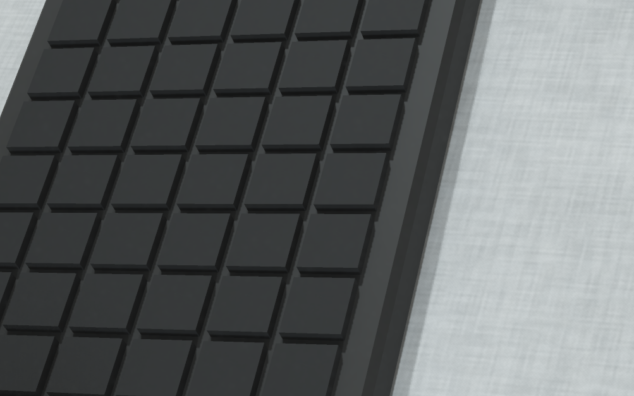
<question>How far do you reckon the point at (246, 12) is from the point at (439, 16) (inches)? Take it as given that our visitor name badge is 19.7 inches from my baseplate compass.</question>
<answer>2.2 inches</answer>
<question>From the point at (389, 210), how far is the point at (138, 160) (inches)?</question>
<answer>2.9 inches</answer>
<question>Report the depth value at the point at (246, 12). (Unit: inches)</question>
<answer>21.2 inches</answer>
